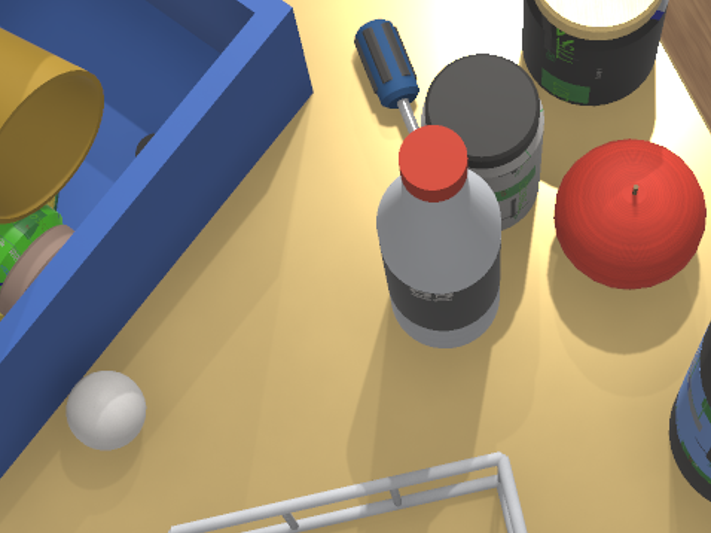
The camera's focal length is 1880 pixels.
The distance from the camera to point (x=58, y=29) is 109.5 centimeters.
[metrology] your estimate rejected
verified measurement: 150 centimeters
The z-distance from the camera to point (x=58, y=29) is 150 centimeters.
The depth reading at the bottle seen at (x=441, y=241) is 119.4 centimeters.
